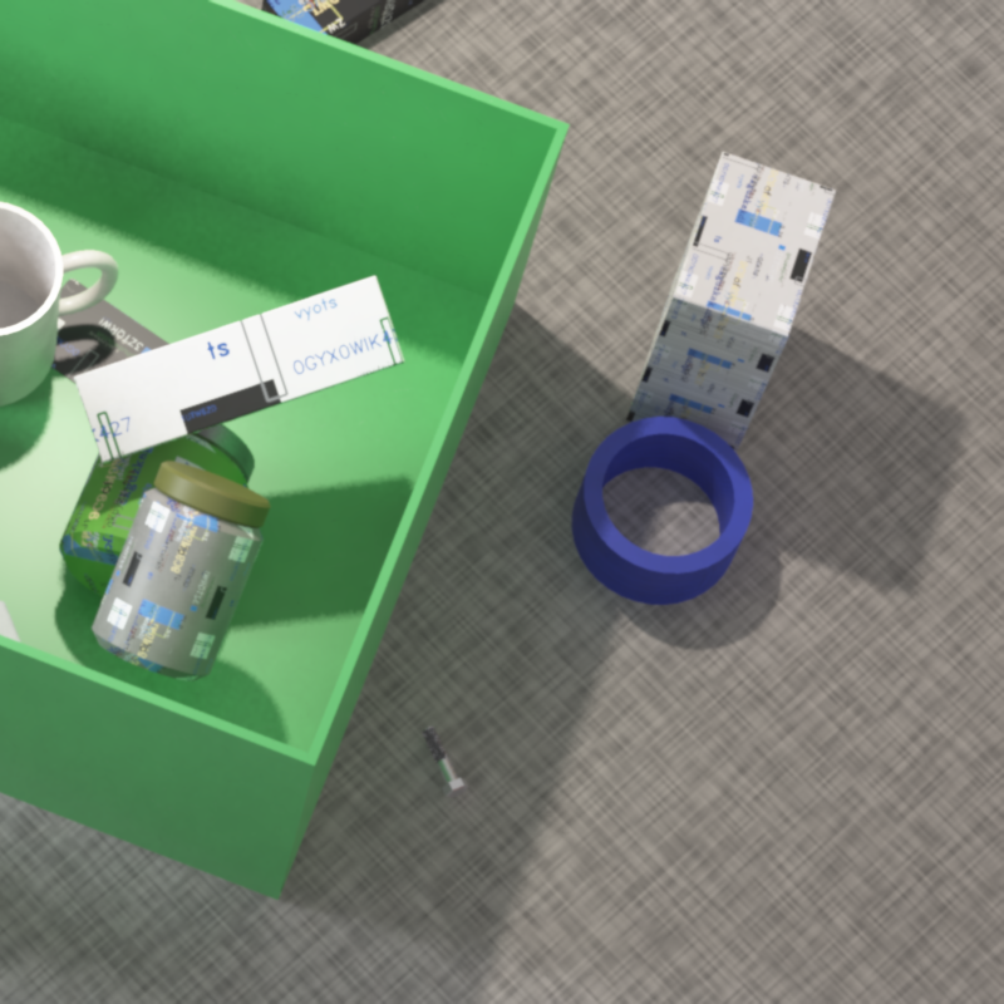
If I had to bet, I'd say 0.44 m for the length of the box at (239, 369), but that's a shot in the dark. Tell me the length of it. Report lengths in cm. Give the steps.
Depth ≈ 232.5 cm
Edge pixels: (88, 420), (389, 319)
Size in the image = √((389 − 88)² + (420 − 319)²) = 317 px
Focal length ≈ 4250 px
Actual size = depth × size in the image / focal length = 232.5 × 317 / 4250 = 17.3 cm
